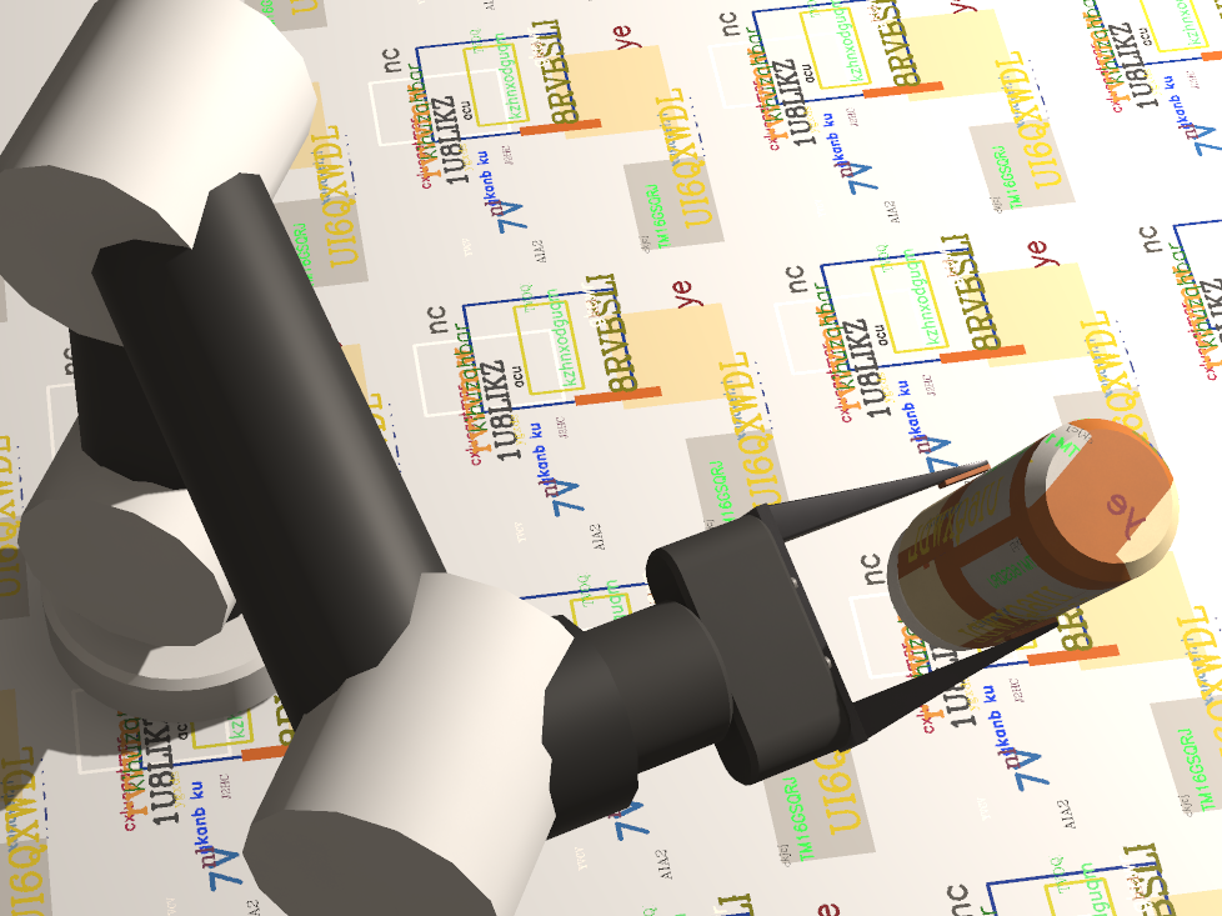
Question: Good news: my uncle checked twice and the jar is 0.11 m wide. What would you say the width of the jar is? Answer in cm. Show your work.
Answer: Real size ≈ 11.0 cm, as given
No estimate is needed, so the answer is 11.0 cm.
